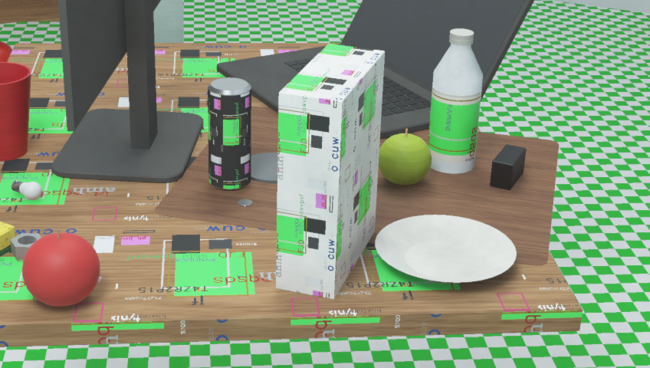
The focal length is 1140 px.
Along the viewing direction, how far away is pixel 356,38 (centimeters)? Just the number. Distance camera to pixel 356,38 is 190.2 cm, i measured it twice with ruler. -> 190.2
